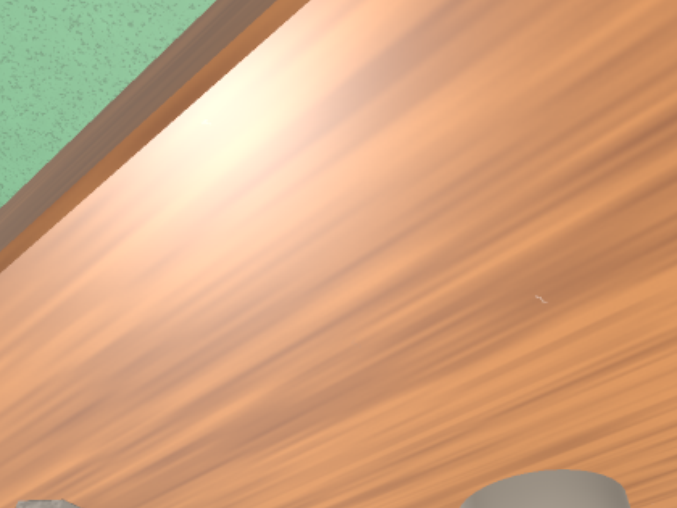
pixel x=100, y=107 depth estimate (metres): 0.886
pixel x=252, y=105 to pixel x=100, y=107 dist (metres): 0.867
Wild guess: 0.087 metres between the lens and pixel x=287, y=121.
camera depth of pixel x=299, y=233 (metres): 0.104
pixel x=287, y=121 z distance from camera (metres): 0.09
